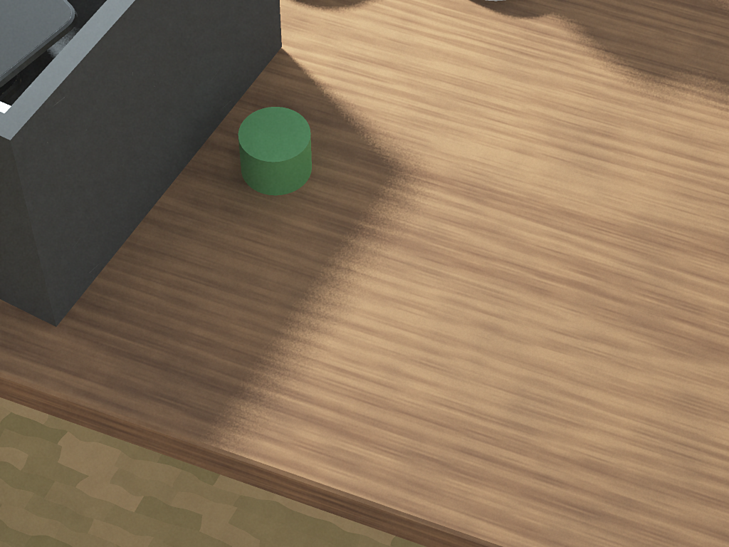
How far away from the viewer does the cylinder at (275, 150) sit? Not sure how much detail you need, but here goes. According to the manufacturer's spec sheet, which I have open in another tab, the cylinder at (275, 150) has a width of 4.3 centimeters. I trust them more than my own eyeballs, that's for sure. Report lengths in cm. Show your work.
True span ≈ 4.3 cm (given)
Endpoints: (240, 152), (311, 149)
Apparent span = √((311 - 240)² + (152 - 149)²) = 71 px
Focal length ≈ 1750 px
Depth = focal length × true span / apparent span = 1750 × 4.3 / 71 = 106.0 cm
